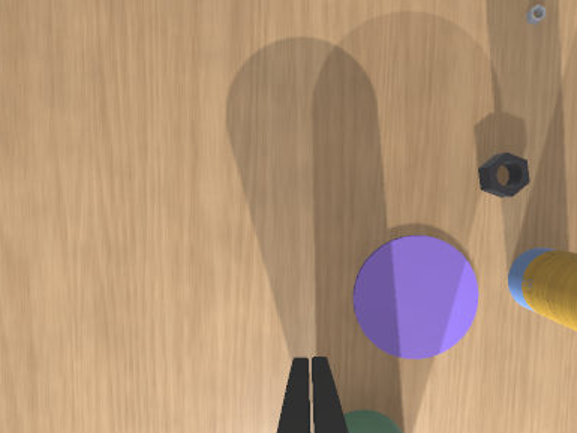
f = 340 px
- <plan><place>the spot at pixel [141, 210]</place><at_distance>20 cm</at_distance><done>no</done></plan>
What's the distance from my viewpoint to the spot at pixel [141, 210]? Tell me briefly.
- It's roughly 23.7 cm from the lens.
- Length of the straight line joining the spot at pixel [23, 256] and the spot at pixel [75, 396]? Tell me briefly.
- Approximately 10.3 cm.
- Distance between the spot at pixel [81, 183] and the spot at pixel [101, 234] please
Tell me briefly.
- About 3.6 cm, straight-line.
